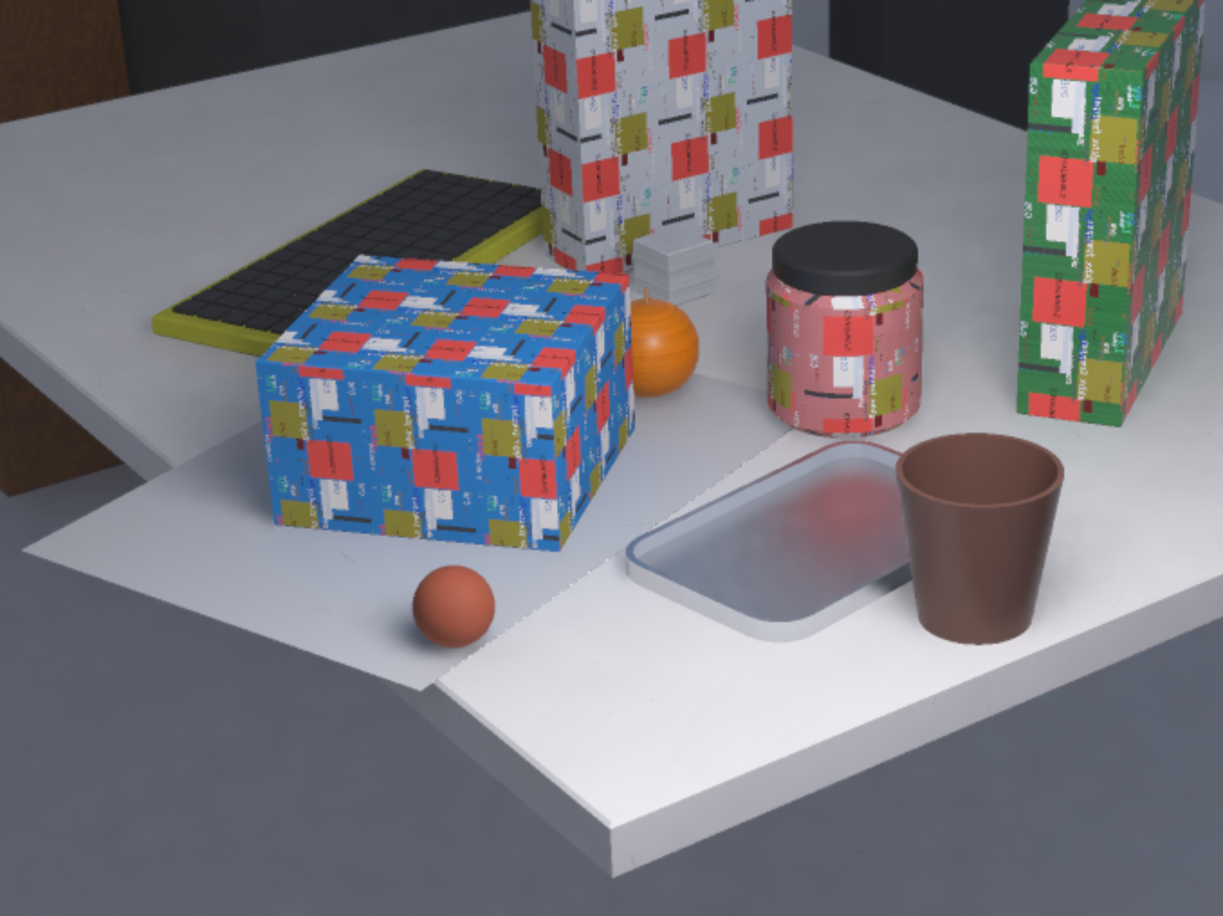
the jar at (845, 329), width 3.4 inches
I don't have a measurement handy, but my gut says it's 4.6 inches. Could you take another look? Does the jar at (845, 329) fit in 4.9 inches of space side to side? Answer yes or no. yes
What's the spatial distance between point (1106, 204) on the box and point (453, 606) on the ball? 17 inches
